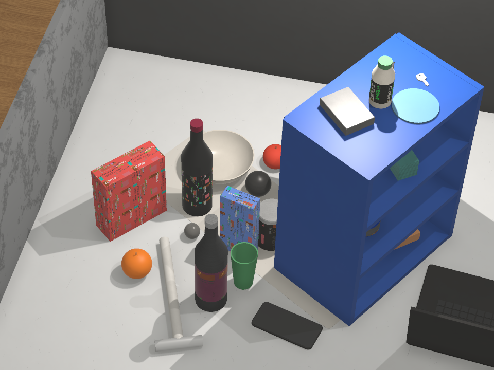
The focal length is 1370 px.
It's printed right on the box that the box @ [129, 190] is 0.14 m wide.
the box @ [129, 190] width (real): 0.14 m
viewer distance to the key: 2.19 m
